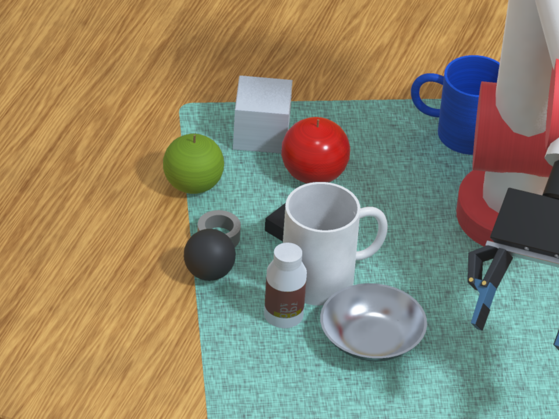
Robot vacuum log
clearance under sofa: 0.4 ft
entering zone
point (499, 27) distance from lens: 11.6 ft
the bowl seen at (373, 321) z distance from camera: 10.2 ft
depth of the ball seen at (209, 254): 10.2 ft
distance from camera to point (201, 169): 10.6 ft
